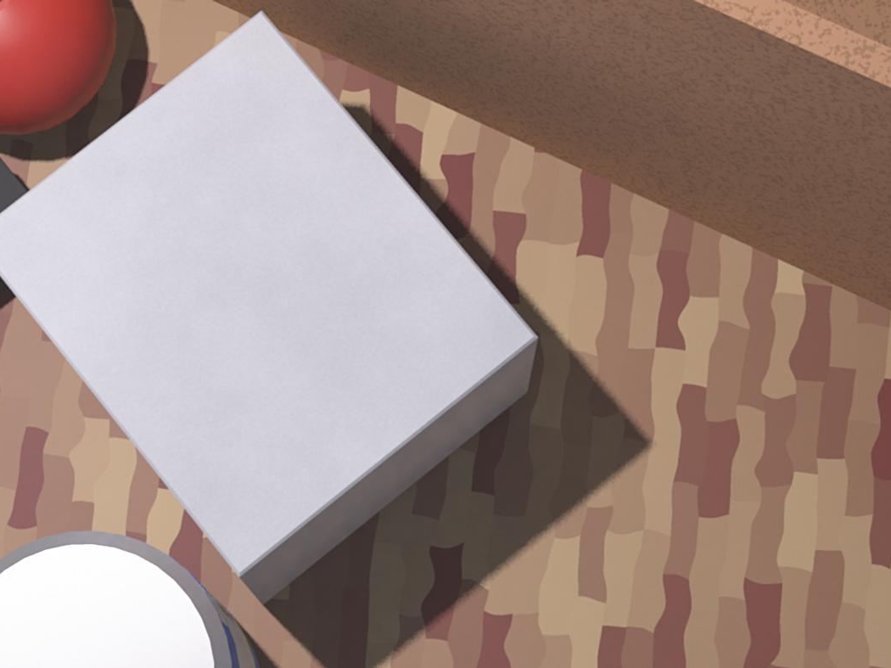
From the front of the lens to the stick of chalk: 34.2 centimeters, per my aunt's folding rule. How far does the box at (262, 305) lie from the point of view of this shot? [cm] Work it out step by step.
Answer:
Physical size ≈ 10.0 cm
Edges: (115, 421), (409, 186)
Size in pixels = √((409 - 115)² + (421 - 186)²) = 376 px
Focal length ≈ 2330 px
Distance from the camera = focal length × physical size / size in pixels = 2330 × 10.0 / 376 = 62.0 cm
